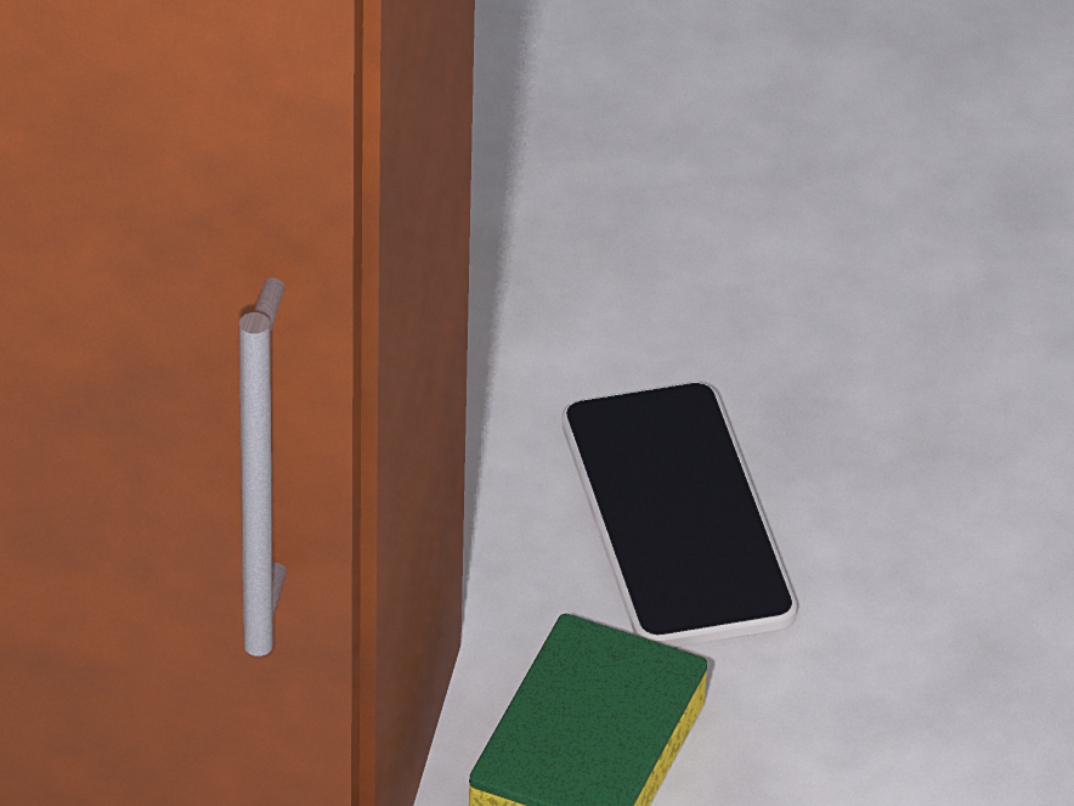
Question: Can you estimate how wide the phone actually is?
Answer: Roughly 7cm.

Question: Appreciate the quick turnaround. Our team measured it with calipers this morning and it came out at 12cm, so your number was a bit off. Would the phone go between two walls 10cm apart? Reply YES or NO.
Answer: NO

